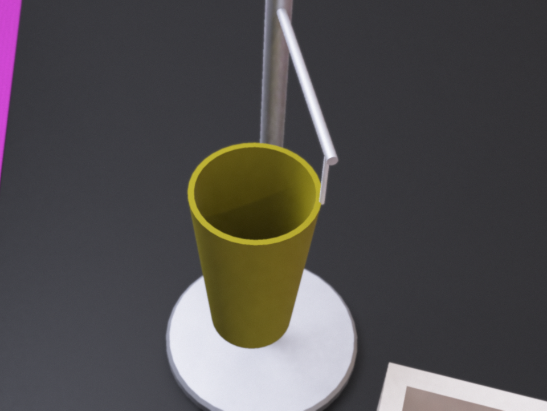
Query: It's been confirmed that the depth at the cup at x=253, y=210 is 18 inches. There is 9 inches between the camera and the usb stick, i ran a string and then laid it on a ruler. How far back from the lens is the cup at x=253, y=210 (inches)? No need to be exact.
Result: 18
